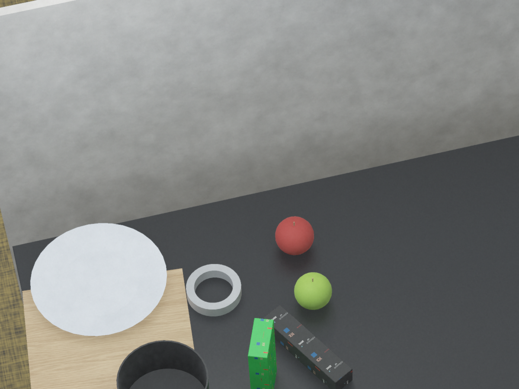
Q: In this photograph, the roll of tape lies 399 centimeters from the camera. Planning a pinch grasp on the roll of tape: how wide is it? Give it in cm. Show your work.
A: Distance: about 399.0 cm (given)
Edges: (186, 290), (241, 290)
Size in pixels = 241 - 186 = 55 px
Focal length: about 2060 px
Physical size = distance * size in pixels / focal length = 399.0 * 55 / 2060 = 10.7 cm
